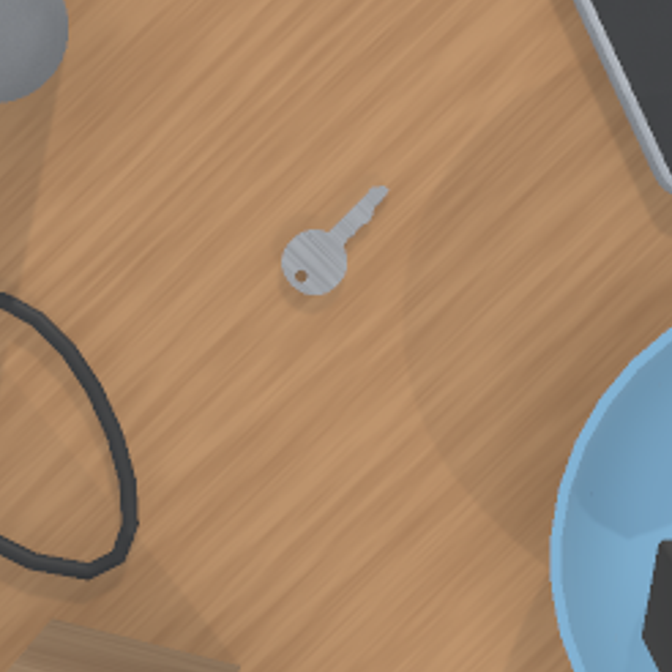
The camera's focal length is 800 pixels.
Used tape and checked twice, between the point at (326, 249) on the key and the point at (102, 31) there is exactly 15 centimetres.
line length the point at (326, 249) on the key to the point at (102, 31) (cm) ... 15
